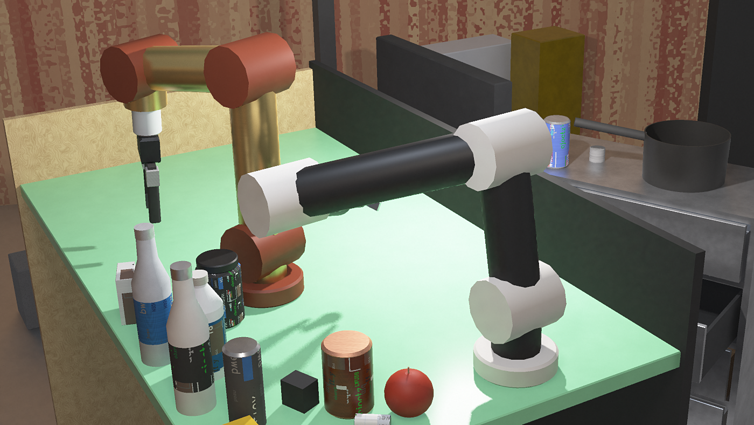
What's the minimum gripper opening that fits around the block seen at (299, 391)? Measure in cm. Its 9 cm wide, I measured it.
9 cm
